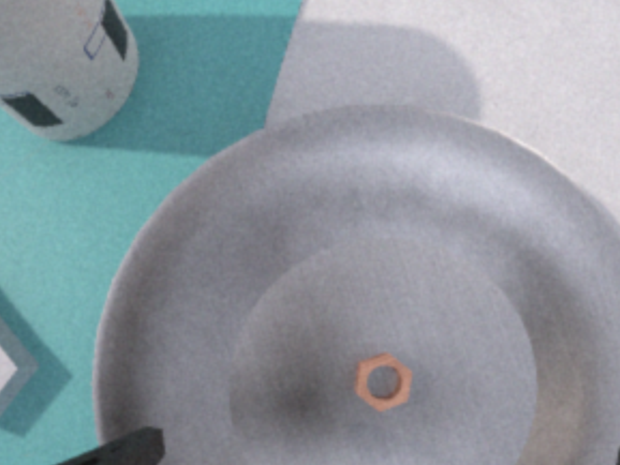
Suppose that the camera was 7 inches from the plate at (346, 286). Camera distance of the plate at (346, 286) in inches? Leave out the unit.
7

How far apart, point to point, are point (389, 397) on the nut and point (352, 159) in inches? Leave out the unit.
3

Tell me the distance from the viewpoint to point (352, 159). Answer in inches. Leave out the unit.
7

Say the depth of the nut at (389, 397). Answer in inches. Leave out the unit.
7

